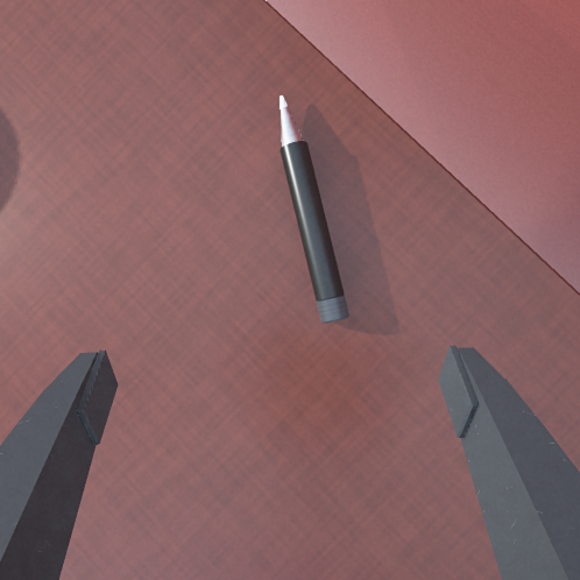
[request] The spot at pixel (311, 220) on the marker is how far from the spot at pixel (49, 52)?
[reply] About 0.209 m, straight-line.
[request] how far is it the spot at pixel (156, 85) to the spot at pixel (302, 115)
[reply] They're about 0.097 m apart.
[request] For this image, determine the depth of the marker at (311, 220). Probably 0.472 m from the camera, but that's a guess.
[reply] 0.275 m.
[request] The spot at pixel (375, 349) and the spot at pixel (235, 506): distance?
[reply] 0.128 m
